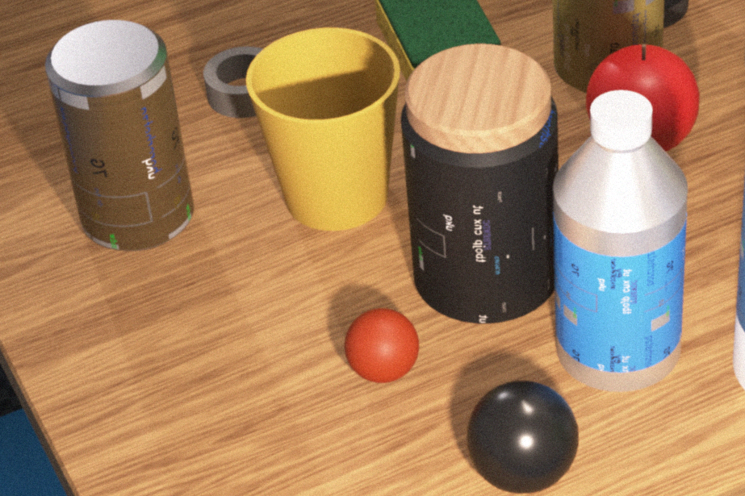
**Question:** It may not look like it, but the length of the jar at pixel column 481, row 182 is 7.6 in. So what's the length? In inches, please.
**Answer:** 7.6 in.

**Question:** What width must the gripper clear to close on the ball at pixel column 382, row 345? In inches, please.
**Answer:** Approx. 1.9 in.

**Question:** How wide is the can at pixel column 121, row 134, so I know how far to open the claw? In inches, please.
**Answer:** Approx. 3.2 in.

